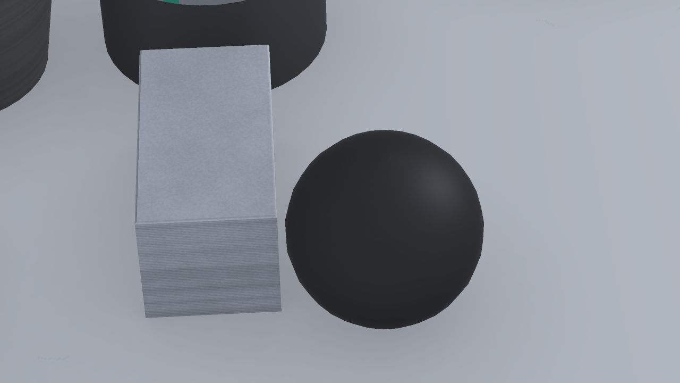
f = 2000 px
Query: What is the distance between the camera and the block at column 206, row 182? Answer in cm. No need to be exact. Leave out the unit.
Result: 57
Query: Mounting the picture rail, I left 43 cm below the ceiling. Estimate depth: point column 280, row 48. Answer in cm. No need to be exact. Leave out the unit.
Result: 65
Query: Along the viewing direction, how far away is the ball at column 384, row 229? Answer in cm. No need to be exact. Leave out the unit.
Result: 54
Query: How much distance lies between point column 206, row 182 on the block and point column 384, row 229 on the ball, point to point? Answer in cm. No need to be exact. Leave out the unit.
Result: 6
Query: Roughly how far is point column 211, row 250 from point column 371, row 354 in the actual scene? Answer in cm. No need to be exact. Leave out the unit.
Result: 6
